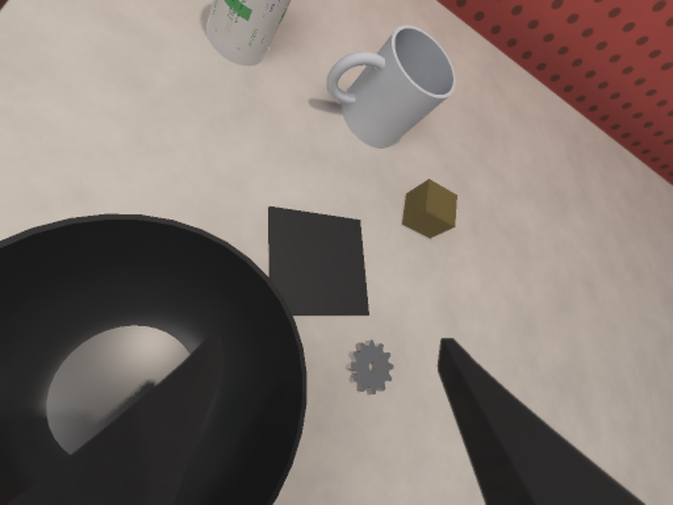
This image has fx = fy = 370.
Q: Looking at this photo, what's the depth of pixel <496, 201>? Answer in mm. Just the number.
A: 443
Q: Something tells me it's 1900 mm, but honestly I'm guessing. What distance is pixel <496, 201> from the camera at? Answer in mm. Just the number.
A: 443
